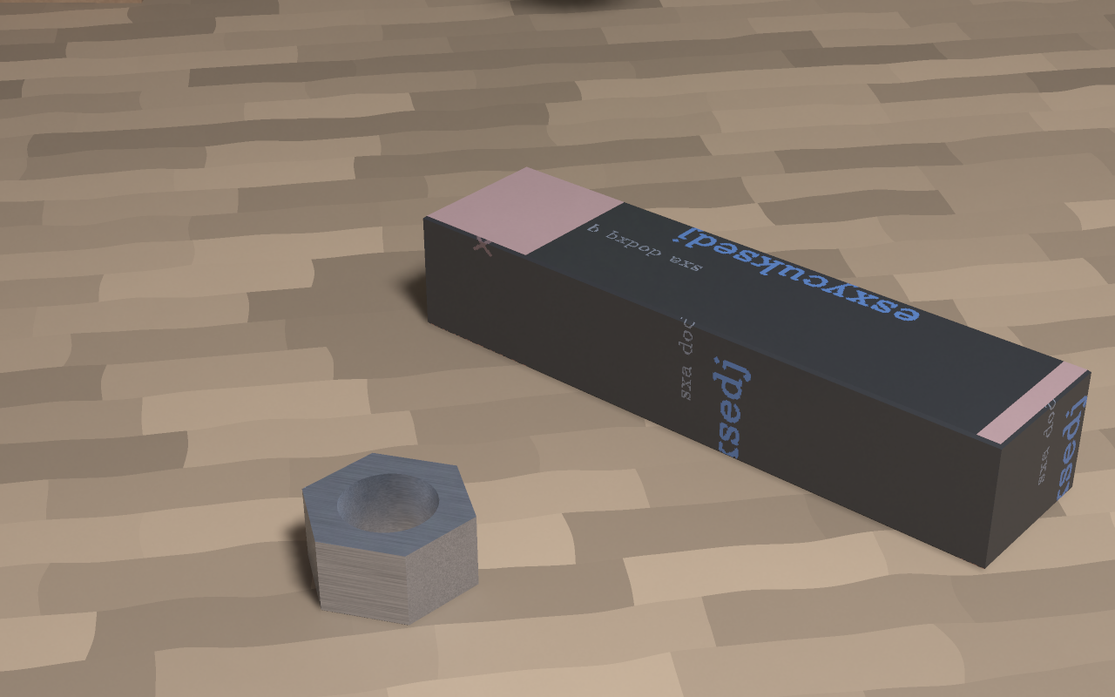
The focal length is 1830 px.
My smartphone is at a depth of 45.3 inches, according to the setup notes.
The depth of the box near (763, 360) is 18.5 inches.
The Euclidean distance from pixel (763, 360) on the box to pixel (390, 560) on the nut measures 4.4 inches.
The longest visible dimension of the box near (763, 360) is 7.7 inches.
